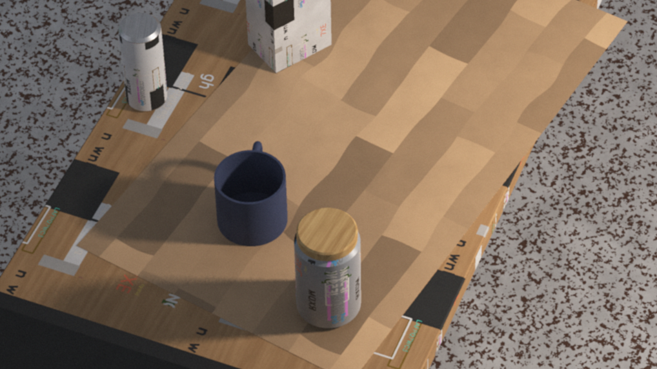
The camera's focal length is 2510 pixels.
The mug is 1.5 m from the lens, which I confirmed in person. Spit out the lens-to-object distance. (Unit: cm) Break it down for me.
Distance from the camera ~ 150.0 cm (given)
No estimate is needed, so the answer is 150.0 cm.
